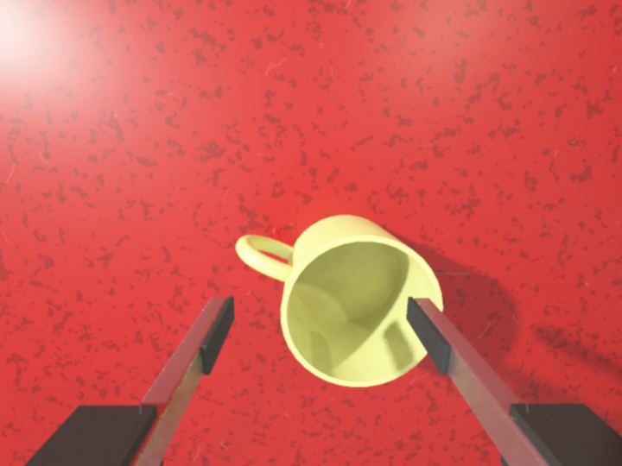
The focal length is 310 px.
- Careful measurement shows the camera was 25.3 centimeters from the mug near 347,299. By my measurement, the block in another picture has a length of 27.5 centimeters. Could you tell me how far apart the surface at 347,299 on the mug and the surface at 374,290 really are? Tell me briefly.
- I get 2.3 centimeters.
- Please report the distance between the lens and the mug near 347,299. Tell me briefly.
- The camera is 25.3 centimeters from the mug near 347,299.
